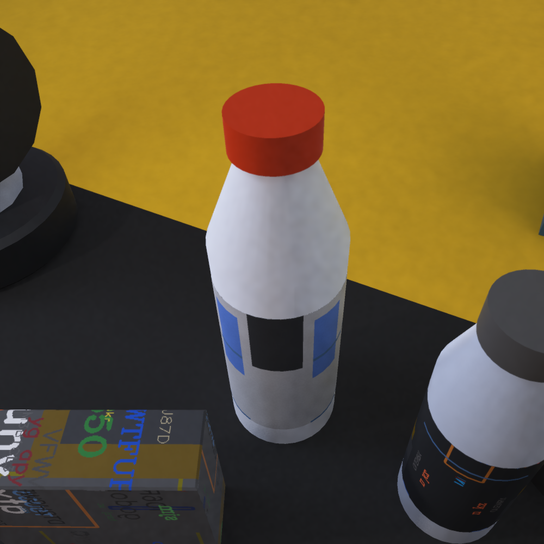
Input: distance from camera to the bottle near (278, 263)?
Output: roughly 0.172m
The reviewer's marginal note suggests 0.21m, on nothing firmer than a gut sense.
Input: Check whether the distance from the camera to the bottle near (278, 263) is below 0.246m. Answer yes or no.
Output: yes
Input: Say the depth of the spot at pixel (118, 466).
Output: roughly 0.181m
